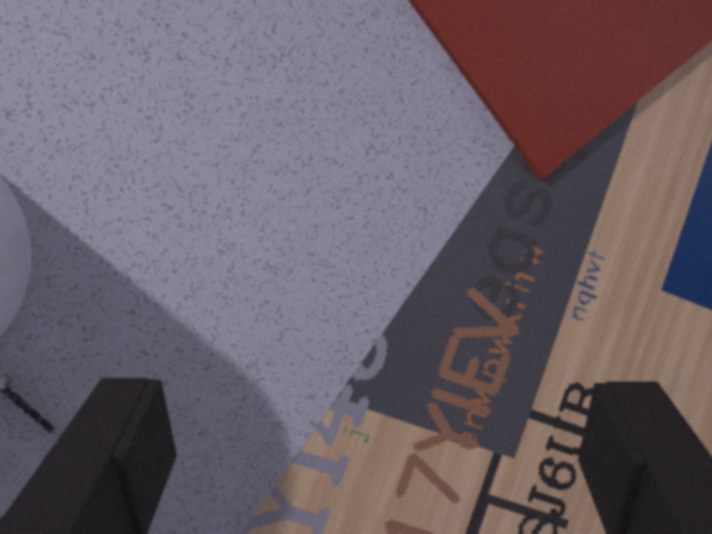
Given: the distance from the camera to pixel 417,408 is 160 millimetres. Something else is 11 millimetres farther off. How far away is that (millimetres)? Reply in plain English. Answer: It works out to 171 millimetres.
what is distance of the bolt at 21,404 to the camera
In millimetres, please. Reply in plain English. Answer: The depth is 142 millimetres.
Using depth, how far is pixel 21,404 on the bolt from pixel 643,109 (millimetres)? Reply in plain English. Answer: Straight line: 174 millimetres.
